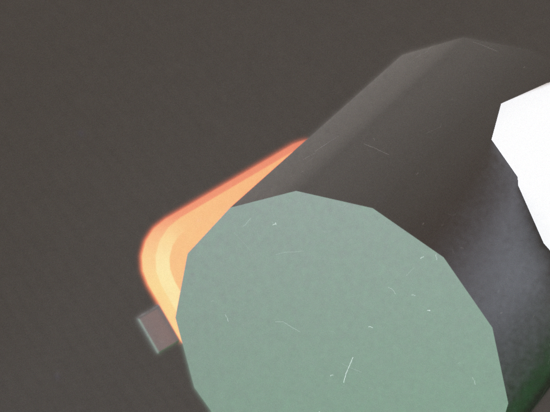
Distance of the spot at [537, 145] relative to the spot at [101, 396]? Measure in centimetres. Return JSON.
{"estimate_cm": 218.3}
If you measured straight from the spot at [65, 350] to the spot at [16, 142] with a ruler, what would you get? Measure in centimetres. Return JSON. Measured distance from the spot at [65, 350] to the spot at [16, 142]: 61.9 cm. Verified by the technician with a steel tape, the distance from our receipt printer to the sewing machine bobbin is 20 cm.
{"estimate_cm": 61.9}
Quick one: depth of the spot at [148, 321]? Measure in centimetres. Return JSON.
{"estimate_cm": 73.8}
